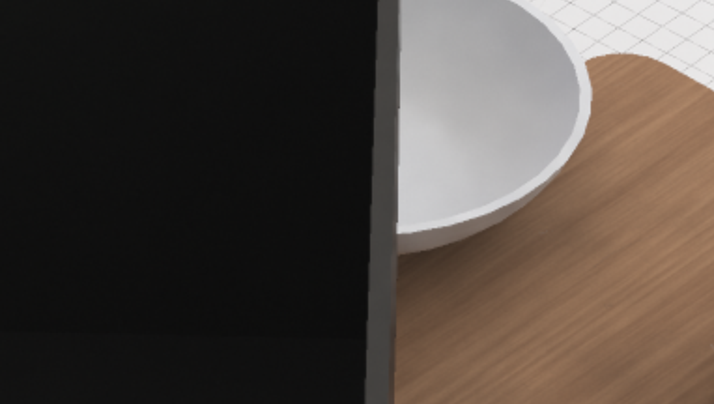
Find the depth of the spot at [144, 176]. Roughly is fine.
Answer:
About 1.4 m.
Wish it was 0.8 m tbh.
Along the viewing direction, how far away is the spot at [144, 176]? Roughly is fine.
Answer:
About 1.4 m.
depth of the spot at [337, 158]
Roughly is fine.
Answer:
About 1.4 m.
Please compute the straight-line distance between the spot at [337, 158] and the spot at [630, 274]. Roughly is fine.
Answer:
About 0.1 m.
